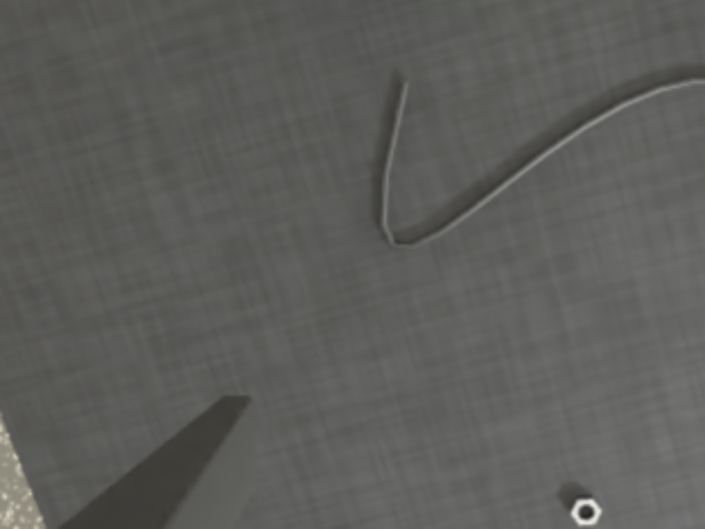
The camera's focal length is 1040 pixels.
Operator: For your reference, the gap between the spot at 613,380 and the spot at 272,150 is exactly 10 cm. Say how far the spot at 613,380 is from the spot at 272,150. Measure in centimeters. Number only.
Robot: 10
